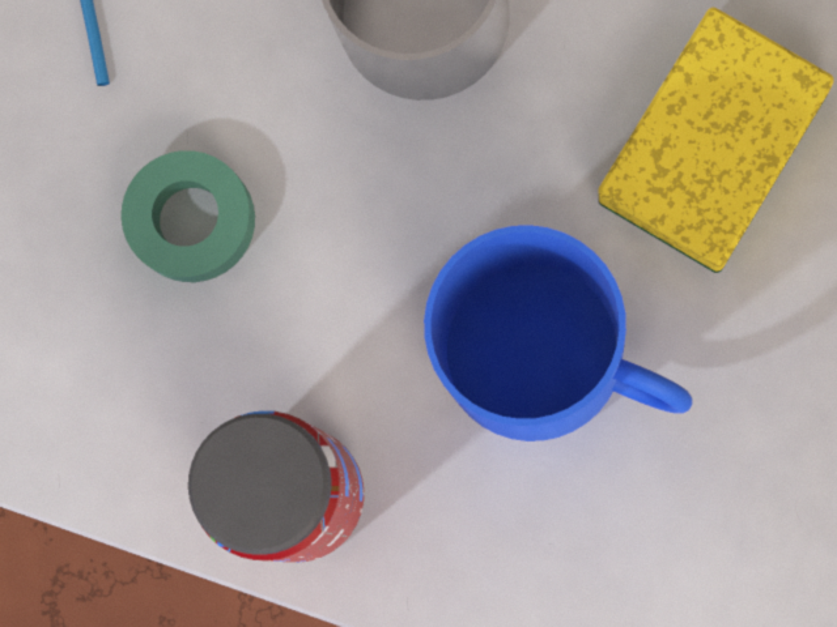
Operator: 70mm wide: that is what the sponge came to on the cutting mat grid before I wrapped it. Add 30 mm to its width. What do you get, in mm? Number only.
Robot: 100
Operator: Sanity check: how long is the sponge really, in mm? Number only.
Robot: 111
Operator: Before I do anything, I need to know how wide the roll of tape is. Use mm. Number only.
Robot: 65
